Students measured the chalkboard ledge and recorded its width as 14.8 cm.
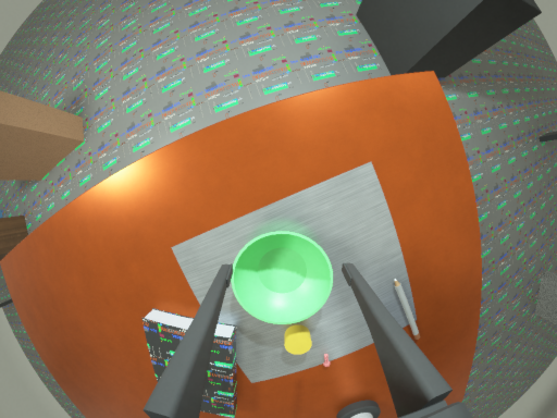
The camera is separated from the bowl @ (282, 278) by 28.5 cm.
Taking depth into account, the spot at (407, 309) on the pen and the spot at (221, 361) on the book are 28.6 cm apart.
